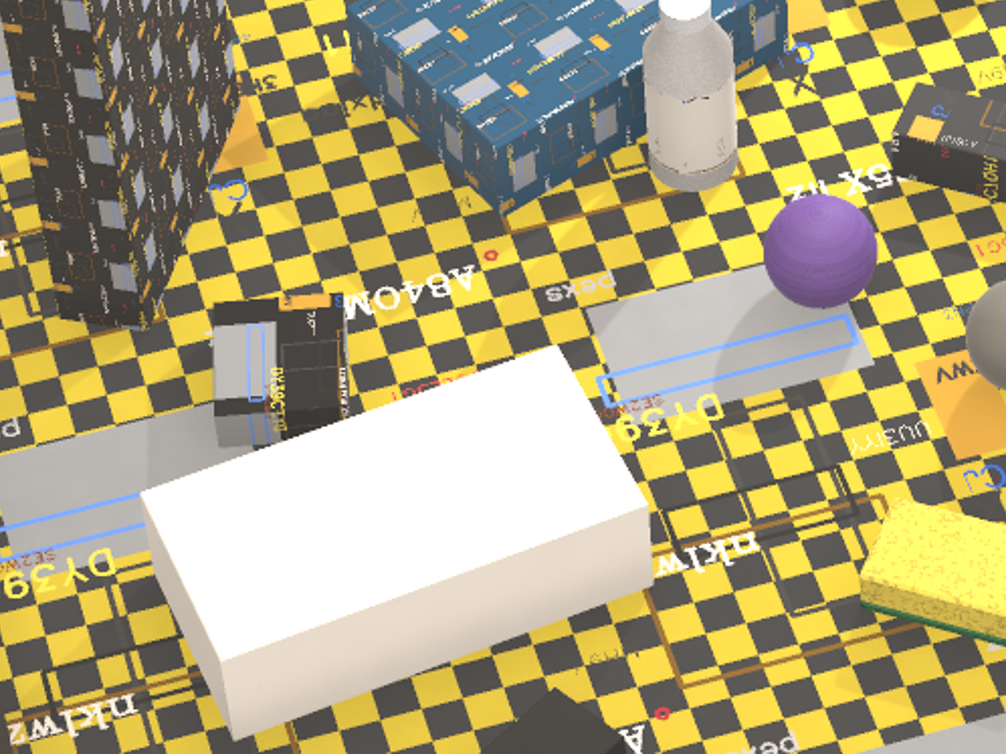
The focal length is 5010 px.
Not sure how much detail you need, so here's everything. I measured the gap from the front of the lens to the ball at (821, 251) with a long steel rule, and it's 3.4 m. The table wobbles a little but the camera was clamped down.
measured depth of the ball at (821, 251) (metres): 3.4
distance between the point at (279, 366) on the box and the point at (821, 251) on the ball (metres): 0.37
